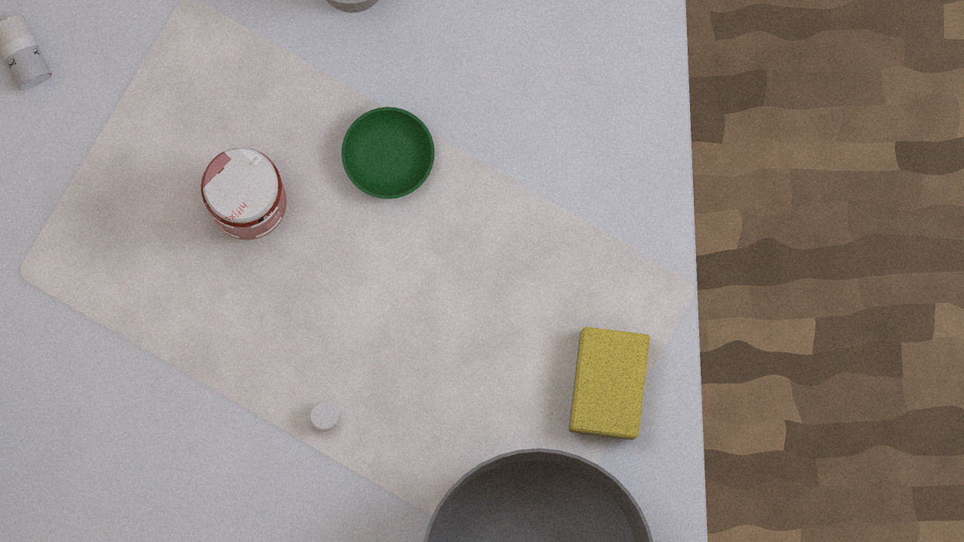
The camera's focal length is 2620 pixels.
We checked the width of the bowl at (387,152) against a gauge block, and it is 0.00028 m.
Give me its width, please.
Roughly 0.08 m. The 0.00028 m figure must have the wrong number or unit.
